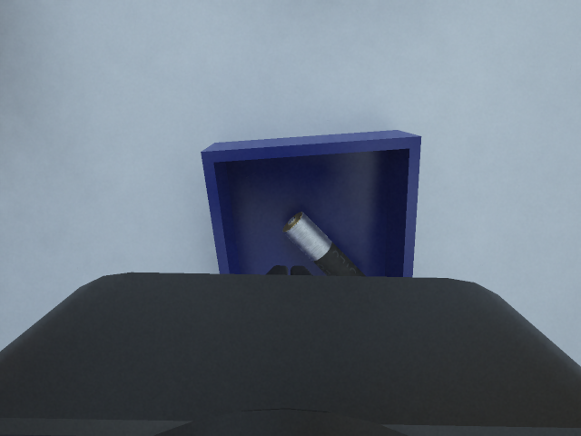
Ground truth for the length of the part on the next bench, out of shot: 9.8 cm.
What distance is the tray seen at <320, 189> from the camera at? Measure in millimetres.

approx. 216 mm

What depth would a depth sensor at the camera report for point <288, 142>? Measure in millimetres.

approx. 186 mm

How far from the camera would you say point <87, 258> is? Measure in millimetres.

approx. 232 mm

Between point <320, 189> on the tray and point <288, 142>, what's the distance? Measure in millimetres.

approx. 44 mm

